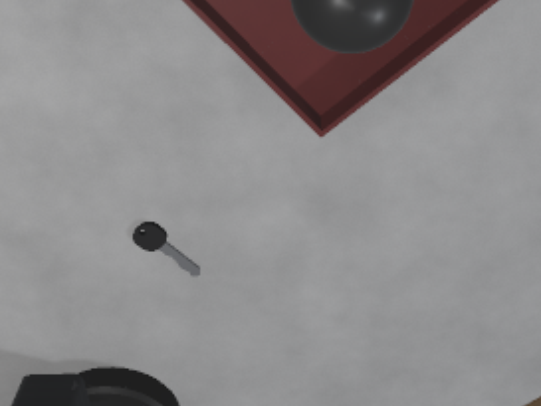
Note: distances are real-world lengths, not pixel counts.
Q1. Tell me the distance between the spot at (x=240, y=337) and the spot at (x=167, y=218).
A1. 10.5 cm

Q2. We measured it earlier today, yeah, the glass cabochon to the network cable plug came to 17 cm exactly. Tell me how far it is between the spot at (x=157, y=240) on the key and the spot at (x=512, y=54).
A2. 23 cm

